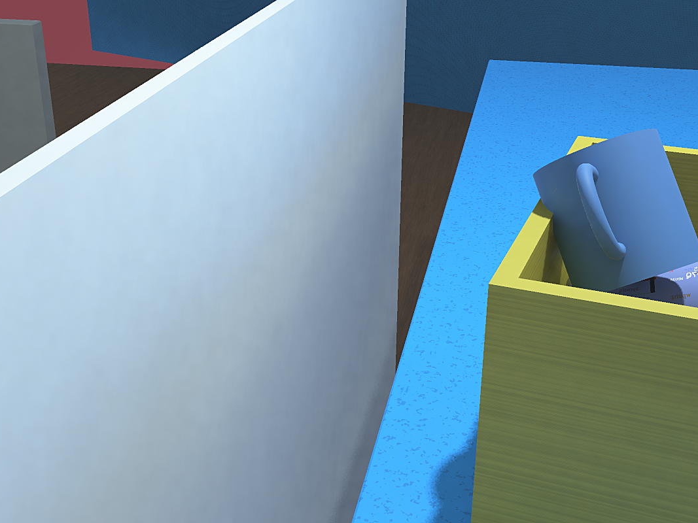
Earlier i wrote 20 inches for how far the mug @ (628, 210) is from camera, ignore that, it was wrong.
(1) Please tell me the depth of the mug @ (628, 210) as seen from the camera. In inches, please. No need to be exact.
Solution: 23 inches
